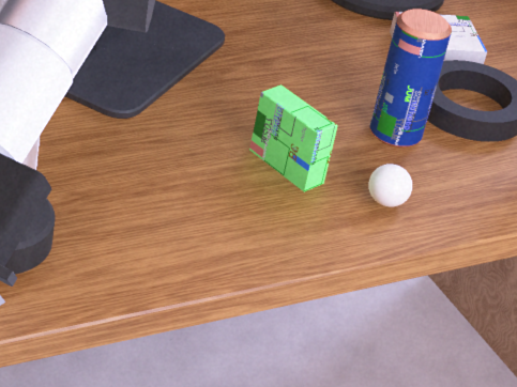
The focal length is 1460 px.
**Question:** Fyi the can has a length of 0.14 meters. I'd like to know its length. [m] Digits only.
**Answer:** 0.14

